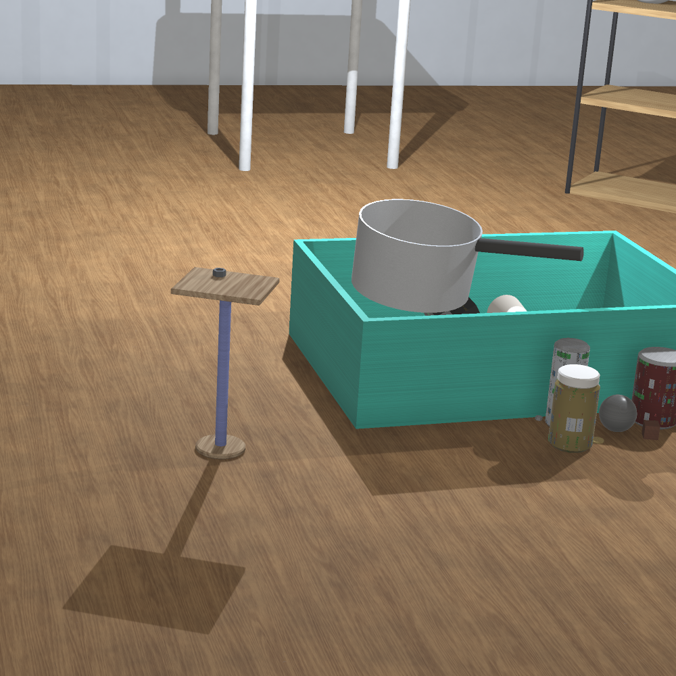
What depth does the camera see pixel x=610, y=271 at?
8.7 ft
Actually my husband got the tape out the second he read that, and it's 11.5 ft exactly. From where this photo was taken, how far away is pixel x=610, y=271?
11.5 ft
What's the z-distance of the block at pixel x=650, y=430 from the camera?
9.6 ft
